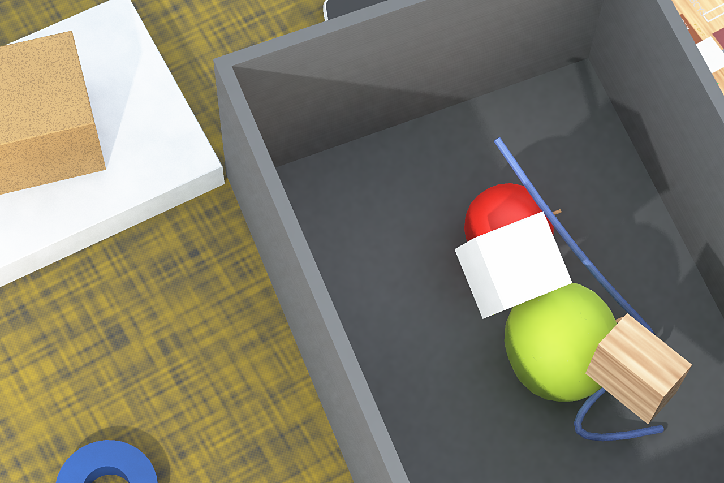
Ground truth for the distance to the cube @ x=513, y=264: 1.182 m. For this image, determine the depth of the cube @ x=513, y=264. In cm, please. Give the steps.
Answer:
Depth ≈ 118.2 cm (your figure)
No estimate is needed, so the answer is 118.2 cm.
